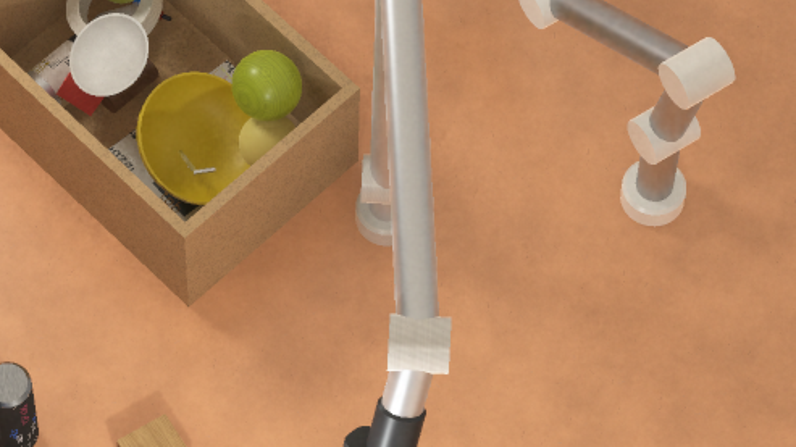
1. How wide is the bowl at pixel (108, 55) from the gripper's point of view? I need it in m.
0.09
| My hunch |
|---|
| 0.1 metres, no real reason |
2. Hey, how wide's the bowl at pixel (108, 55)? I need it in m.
0.09
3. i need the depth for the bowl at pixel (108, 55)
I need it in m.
4.34
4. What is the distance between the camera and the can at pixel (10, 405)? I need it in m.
4.12
